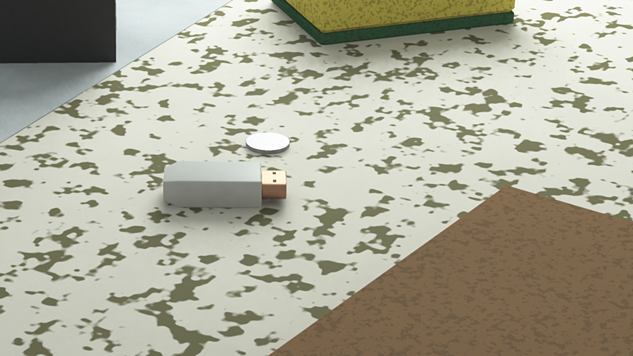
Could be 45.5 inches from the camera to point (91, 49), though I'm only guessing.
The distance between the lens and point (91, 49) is 33.2 inches.
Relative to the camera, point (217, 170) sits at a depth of 28.2 inches.
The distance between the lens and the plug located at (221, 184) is 27.8 inches.
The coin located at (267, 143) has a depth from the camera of 30.1 inches.
